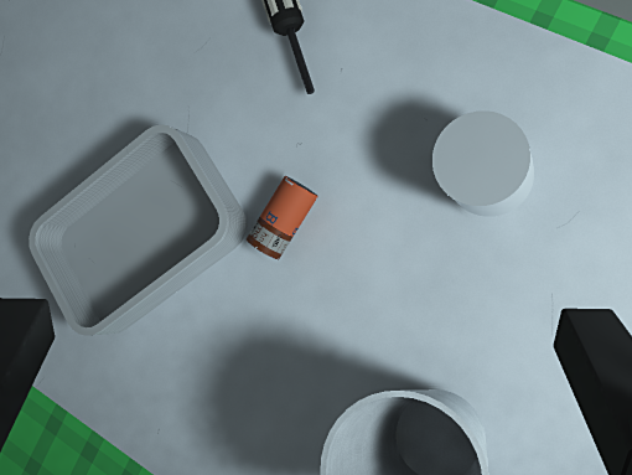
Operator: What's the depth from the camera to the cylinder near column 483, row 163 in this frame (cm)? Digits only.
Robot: 41.2
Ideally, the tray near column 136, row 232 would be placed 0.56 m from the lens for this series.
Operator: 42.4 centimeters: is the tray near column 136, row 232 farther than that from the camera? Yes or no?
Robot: Yes
